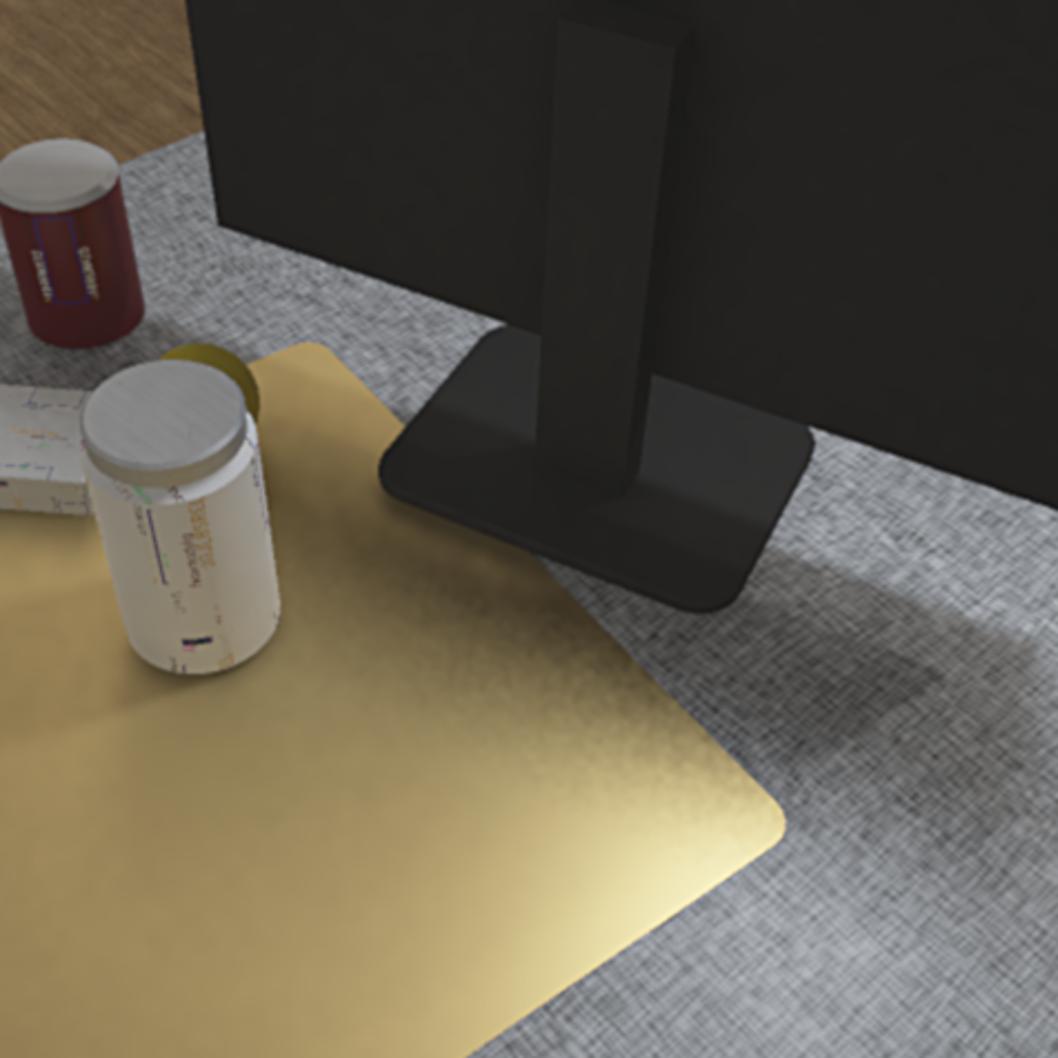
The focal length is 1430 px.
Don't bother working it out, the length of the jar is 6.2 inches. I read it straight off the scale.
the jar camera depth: 25.1 inches.
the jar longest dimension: 6.2 inches.
